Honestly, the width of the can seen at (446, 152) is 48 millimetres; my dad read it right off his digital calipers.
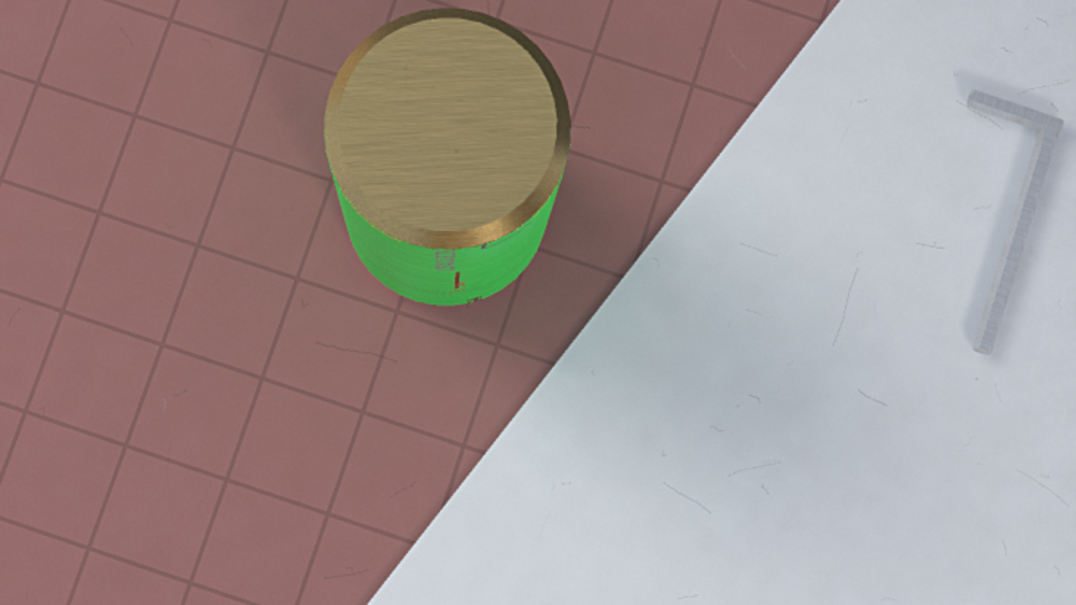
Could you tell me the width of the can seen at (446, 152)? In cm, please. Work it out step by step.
Real size = 4.8 cm (from the question)
Answer: 4.8 cm
